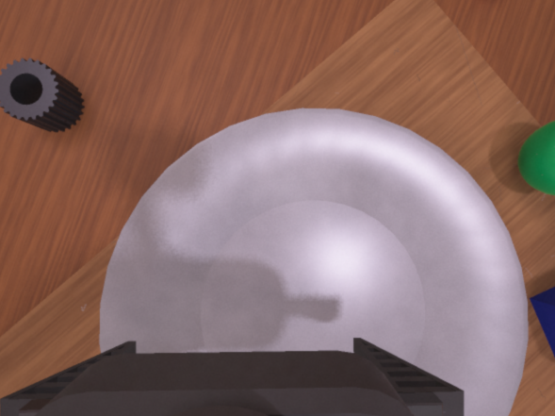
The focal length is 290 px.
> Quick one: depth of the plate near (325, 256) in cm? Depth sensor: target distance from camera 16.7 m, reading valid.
It looks closer to 16.7 cm, so I'd double-check that 16.7 m.
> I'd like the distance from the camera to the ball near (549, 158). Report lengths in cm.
approx. 15 cm
